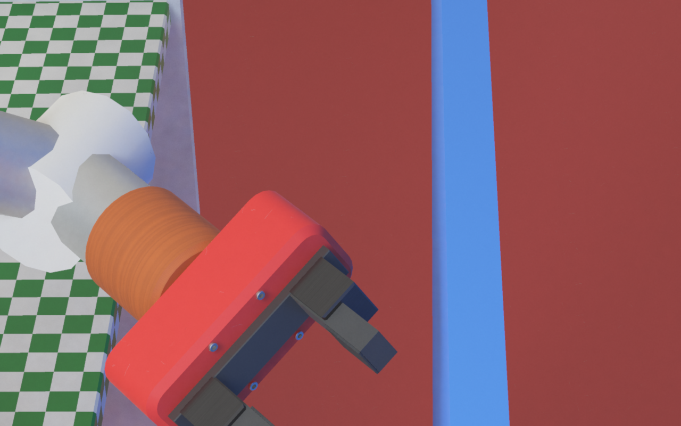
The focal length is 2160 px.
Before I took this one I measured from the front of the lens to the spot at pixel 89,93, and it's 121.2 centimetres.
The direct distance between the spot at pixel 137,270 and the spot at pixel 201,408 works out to 8.9 centimetres.
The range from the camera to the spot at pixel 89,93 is 121.2 centimetres.
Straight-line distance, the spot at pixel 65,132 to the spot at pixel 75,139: 0.7 centimetres.
